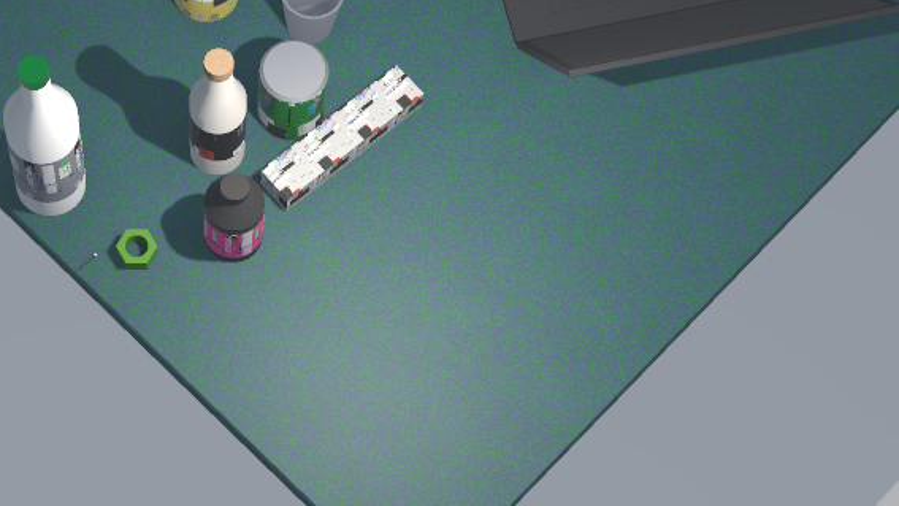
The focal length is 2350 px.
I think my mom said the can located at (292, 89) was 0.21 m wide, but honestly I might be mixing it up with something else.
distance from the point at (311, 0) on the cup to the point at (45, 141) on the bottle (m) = 0.42
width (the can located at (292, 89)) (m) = 0.07
